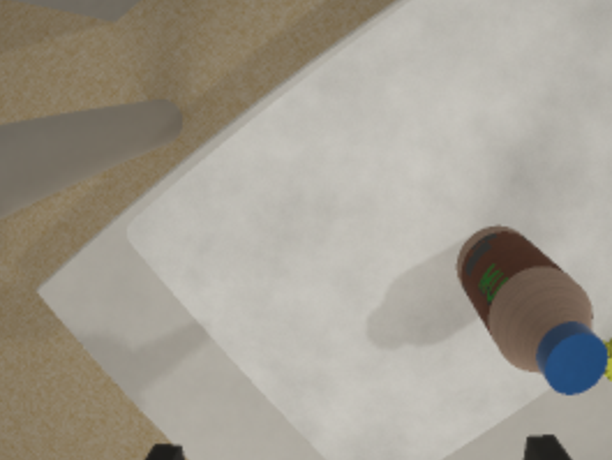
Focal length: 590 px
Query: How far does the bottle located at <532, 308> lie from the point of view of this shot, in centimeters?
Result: ~25.7 centimeters.
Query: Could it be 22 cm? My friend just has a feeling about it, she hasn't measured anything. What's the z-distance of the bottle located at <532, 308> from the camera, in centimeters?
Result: ~25.7 centimeters.
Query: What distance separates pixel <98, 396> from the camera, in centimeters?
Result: ~127.4 centimeters.
